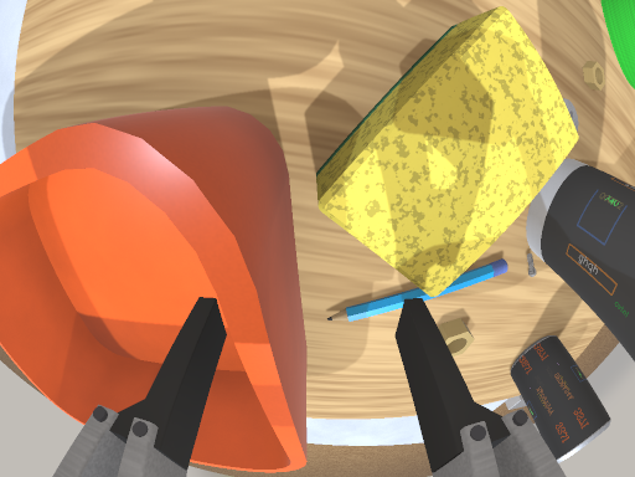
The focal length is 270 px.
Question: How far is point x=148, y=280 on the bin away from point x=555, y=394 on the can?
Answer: 32.7 cm

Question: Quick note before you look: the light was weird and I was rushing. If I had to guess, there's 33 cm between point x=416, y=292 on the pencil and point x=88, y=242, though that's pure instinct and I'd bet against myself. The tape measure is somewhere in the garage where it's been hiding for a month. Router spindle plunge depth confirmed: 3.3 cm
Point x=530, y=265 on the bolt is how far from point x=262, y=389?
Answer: 17.4 cm

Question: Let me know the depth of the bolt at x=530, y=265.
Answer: 13.7 cm

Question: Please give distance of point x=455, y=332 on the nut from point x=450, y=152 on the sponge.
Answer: 12.8 cm

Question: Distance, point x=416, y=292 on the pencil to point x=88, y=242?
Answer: 19.9 cm

